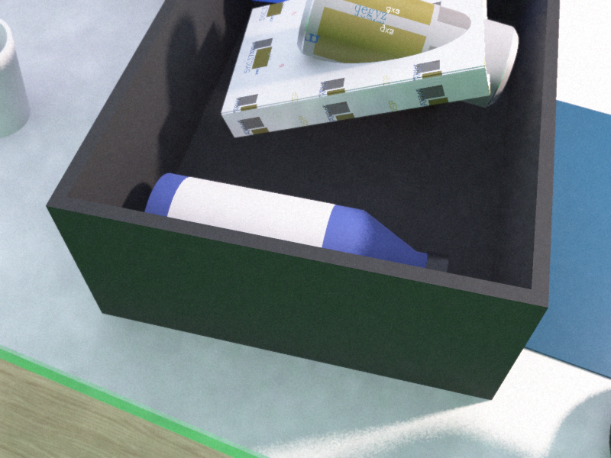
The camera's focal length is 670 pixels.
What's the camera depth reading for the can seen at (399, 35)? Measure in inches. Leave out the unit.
16.3
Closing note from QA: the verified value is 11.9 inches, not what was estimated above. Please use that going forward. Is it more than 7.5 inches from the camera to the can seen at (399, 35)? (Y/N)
Y
